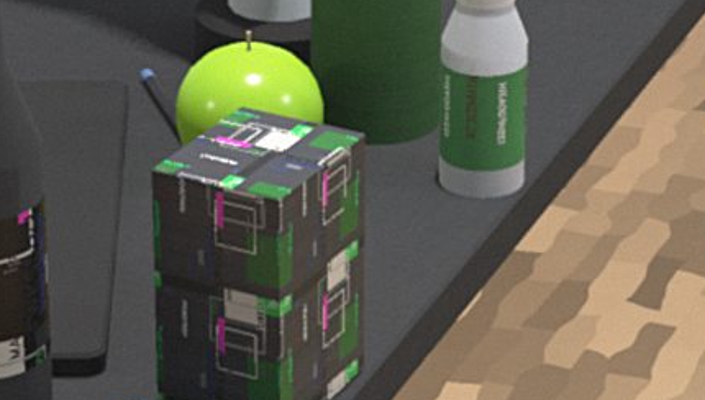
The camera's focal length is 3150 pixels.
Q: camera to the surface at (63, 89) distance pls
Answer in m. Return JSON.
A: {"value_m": 1.71}
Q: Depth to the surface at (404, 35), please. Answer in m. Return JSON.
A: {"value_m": 1.65}
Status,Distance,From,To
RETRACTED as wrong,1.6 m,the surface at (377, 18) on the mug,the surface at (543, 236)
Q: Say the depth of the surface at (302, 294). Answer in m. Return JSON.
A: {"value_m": 1.38}
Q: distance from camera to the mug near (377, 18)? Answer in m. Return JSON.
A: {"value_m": 1.65}
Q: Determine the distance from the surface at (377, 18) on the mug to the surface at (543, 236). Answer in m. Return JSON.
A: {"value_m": 1.63}
